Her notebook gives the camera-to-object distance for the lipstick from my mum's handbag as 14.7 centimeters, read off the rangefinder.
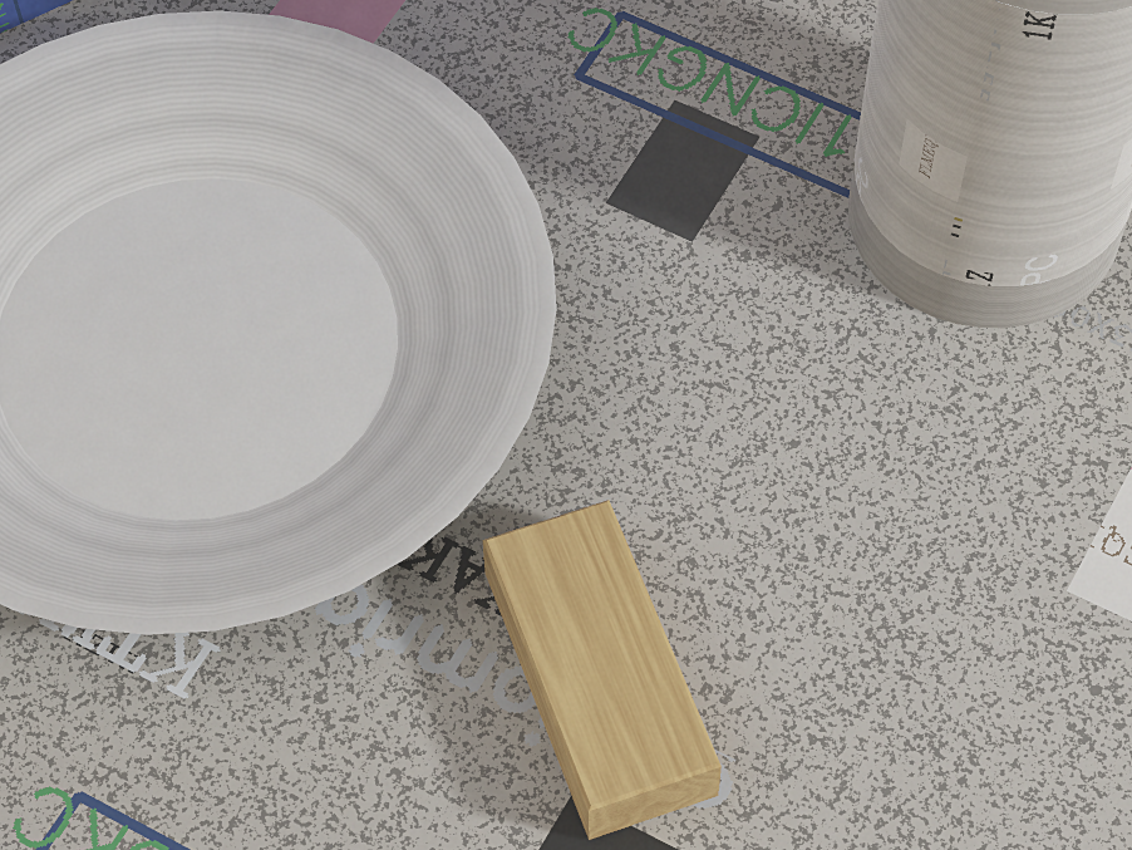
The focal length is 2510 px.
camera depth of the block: 45.9 centimeters
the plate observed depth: 50.7 centimeters
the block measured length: 6 centimeters
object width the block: 2.7 centimeters
